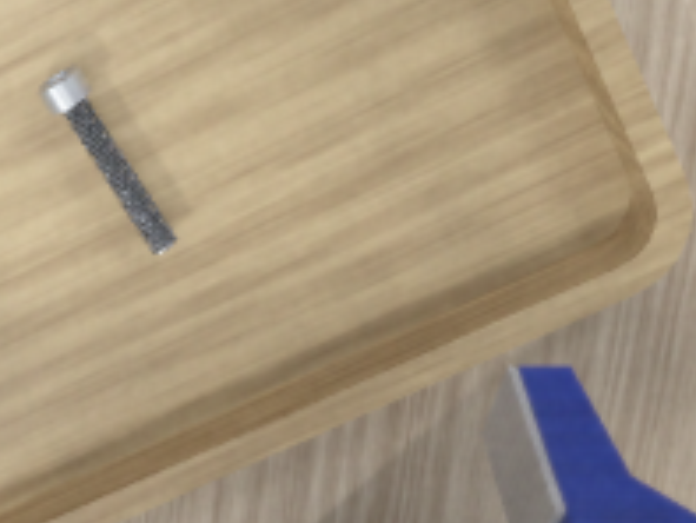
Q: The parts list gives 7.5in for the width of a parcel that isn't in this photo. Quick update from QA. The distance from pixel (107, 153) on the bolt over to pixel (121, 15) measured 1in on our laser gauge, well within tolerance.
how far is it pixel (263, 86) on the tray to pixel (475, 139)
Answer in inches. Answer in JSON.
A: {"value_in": 1.6}
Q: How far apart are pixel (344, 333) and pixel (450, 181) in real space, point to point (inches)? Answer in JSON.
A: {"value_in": 1.4}
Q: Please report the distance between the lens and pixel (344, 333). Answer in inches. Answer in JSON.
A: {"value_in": 10.5}
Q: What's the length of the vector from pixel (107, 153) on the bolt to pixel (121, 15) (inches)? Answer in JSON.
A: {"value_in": 1}
